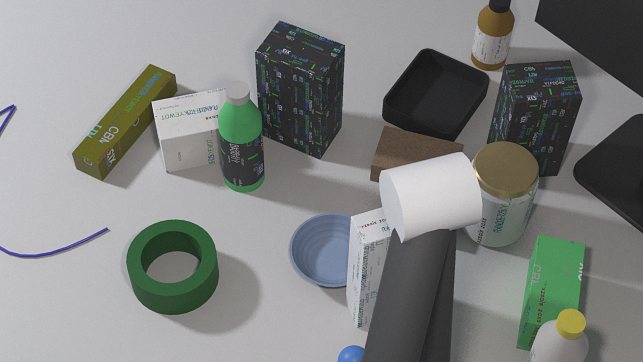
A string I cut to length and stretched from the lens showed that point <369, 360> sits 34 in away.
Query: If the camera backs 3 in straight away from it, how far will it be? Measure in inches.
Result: 37 in
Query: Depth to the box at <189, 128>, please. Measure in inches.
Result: 52 in
